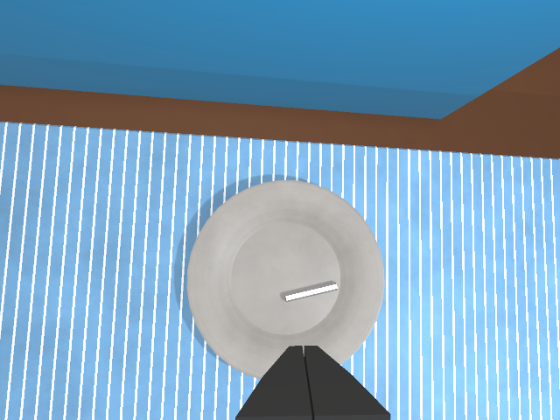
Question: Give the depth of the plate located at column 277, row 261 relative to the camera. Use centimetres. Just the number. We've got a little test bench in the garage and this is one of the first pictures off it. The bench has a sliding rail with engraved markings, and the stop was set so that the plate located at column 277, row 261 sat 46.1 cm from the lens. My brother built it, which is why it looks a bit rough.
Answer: 46.1

